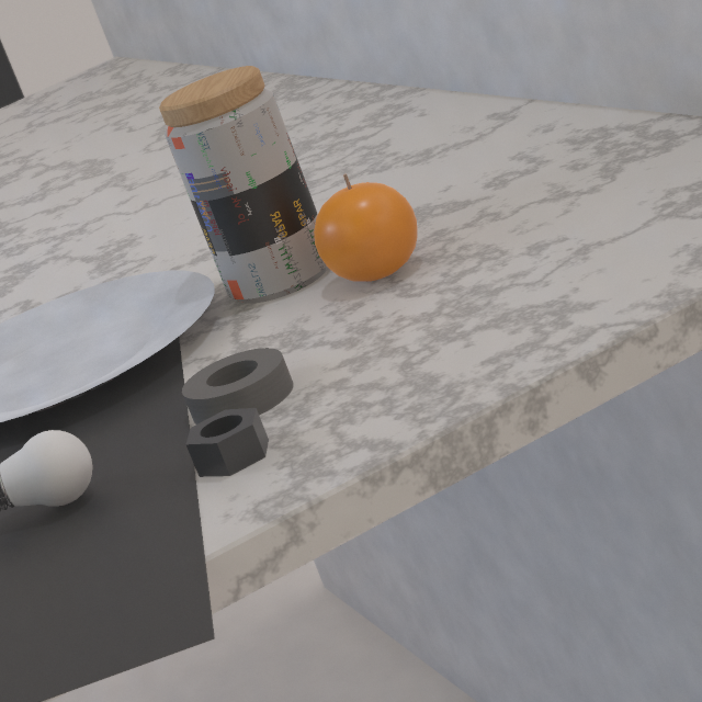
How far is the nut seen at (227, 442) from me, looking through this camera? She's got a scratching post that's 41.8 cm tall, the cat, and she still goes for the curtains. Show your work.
Actual size ≈ 4.2 cm
Edges: (191, 457), (264, 427)
Size in the image = √((264 − 191)² + (457 − 427)²) = 79 px
Focal length ≈ 1770 px
Depth = focal length × actual size ÷ size in the image = 1770 × 4.2 ÷ 79 = 94.1 cm
